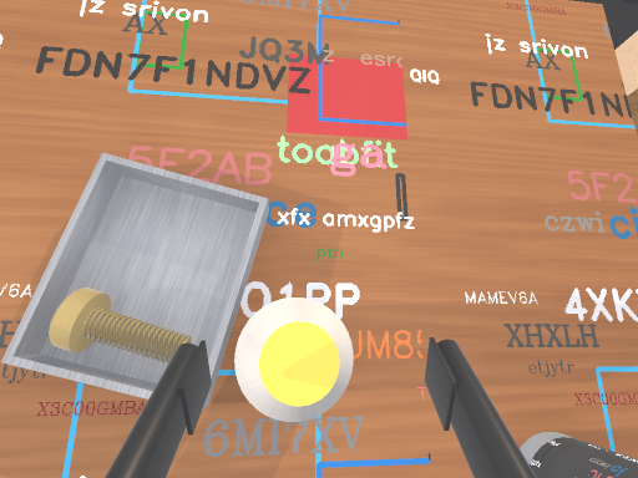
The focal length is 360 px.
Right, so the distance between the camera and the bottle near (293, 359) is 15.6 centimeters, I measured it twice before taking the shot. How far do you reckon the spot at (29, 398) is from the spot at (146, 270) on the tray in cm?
12.3 centimeters
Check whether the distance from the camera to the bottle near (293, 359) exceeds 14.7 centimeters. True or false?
True
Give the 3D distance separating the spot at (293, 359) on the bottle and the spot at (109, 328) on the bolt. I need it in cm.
16.8 centimeters
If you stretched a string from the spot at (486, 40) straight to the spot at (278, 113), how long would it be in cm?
26.2 centimeters
